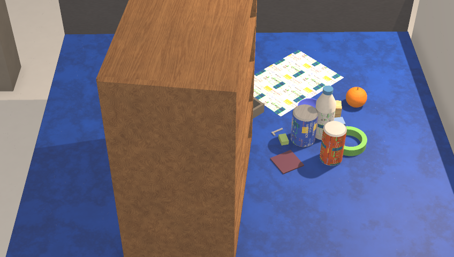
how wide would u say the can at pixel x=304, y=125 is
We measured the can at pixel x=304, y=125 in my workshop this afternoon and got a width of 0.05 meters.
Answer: The answer is 0.05 meters.
